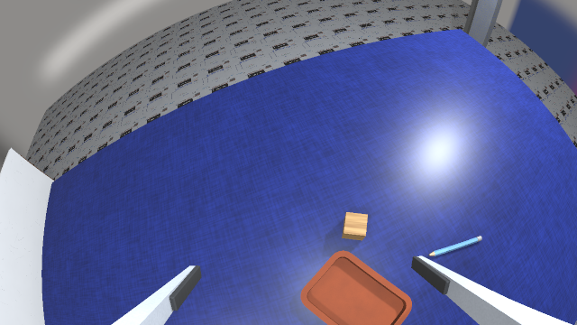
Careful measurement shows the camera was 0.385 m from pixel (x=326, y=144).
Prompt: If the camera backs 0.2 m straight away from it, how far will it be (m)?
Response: 0.585 m.

